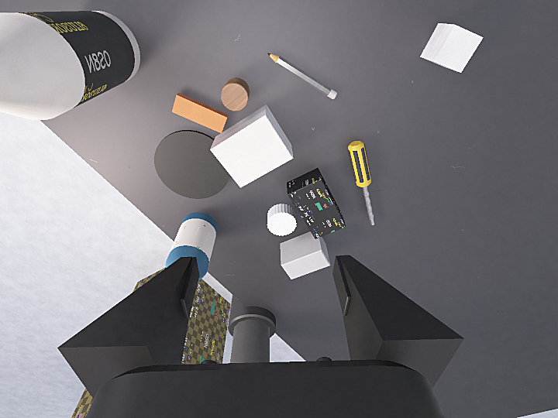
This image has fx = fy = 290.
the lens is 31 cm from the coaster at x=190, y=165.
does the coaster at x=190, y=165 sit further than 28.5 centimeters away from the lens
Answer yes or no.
yes
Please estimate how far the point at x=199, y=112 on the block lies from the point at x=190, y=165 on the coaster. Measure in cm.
6 centimeters
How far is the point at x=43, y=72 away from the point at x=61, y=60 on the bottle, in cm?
1.2 centimeters
